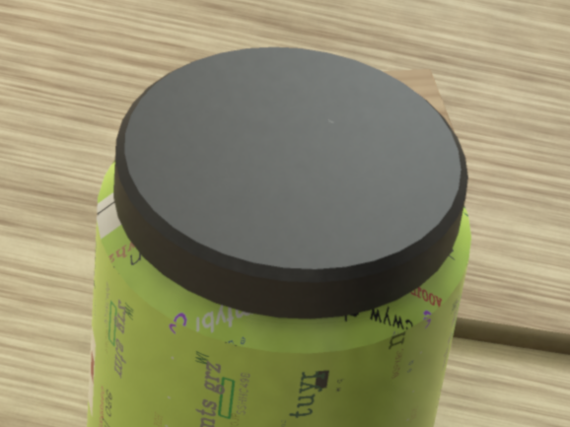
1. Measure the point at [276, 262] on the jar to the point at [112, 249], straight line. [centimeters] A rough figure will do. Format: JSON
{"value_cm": 4}
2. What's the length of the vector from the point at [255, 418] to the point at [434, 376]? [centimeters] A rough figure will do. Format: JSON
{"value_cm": 5}
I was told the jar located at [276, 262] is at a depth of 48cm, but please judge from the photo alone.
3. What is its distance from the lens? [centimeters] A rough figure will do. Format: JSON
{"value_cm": 45}
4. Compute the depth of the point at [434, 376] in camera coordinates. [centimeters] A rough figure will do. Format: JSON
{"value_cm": 50}
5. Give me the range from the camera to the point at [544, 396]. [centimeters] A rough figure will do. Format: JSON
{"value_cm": 59}
